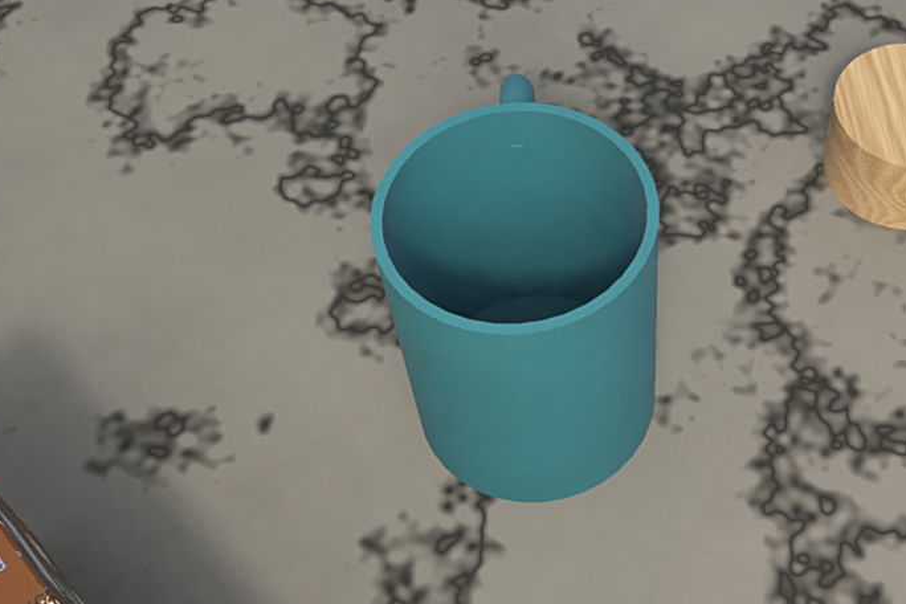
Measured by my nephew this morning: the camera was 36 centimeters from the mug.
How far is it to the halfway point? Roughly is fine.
18 centimeters.
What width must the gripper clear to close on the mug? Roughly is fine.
6 centimeters.
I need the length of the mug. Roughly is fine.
10 centimeters.
